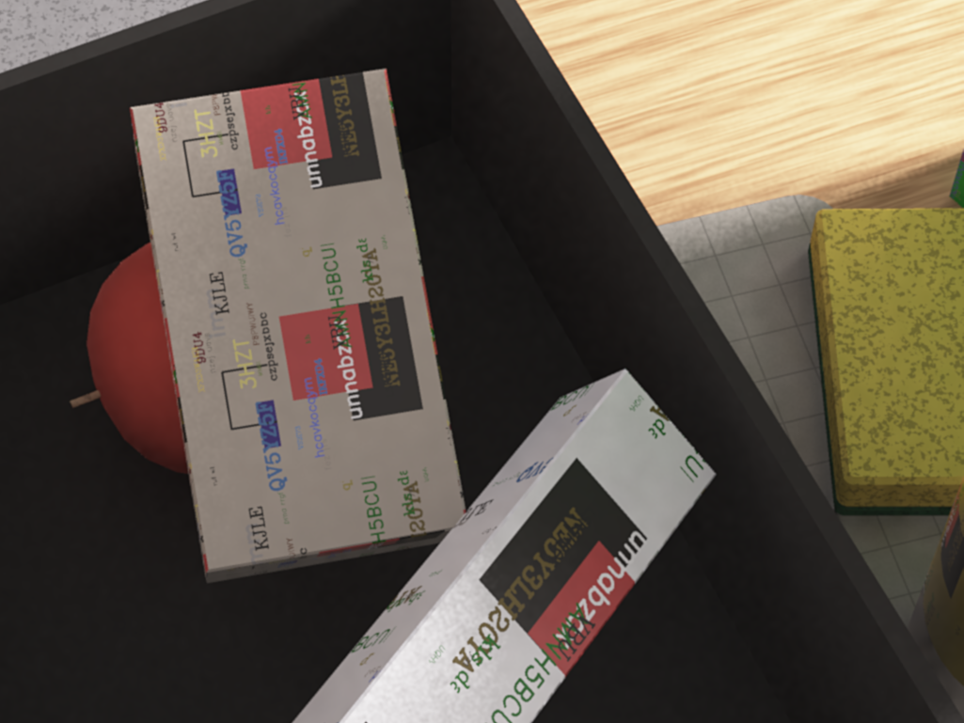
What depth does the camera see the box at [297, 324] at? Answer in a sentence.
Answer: It's 70.5cm away.
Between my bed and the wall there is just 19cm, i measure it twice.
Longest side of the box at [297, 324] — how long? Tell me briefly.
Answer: Somewhere around 14.4cm.
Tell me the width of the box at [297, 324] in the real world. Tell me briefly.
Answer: 7.8cm or so.
